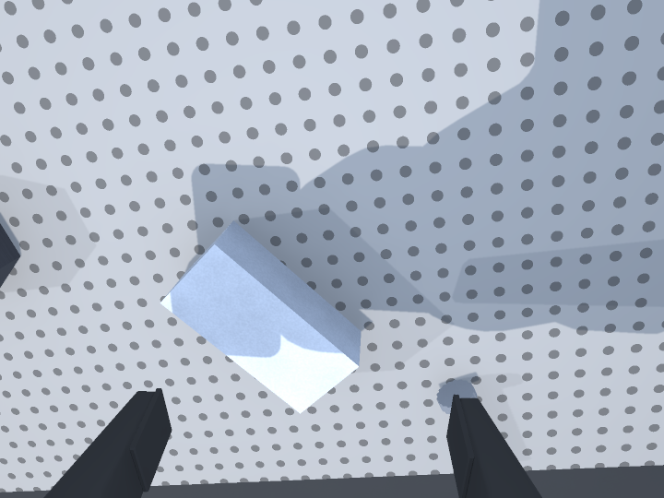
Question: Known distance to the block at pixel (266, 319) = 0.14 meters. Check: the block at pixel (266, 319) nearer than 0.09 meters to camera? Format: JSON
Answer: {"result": false}

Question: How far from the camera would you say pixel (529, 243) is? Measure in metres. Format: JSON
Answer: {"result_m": 0.144}

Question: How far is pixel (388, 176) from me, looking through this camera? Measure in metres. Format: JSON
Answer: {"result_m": 0.14}

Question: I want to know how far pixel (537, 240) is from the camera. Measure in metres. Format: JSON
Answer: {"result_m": 0.143}

